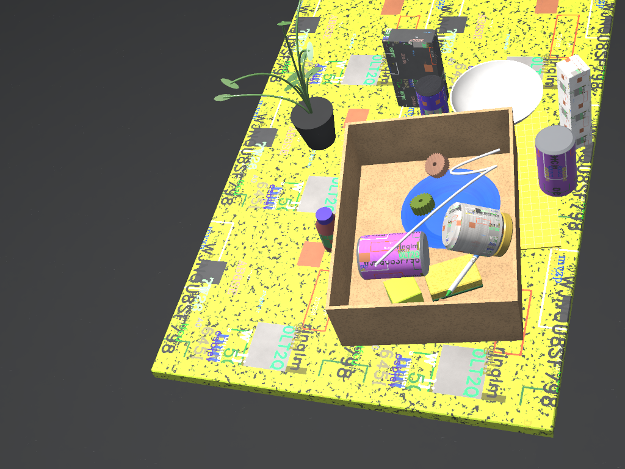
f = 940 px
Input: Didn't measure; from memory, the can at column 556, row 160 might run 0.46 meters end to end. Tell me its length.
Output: 0.13 meters
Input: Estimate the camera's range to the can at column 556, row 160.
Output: 1.57 meters
